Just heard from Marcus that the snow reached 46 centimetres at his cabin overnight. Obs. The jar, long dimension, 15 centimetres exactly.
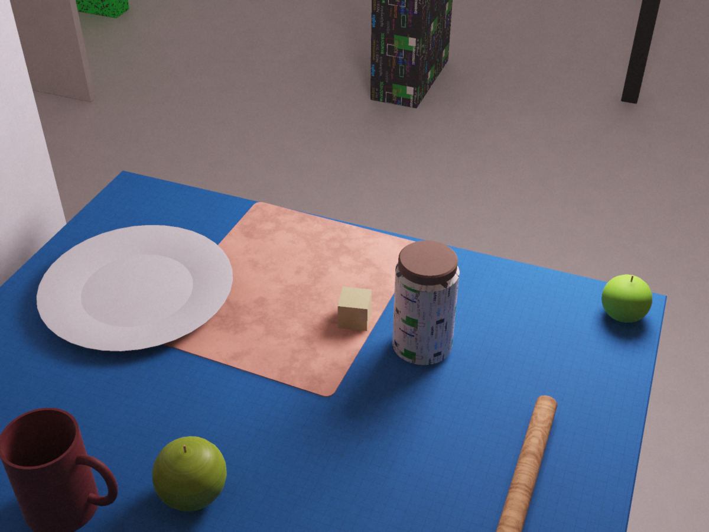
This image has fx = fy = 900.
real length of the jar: 15 centimetres
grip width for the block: 4 centimetres
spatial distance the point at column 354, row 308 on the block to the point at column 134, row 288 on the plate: 30 centimetres
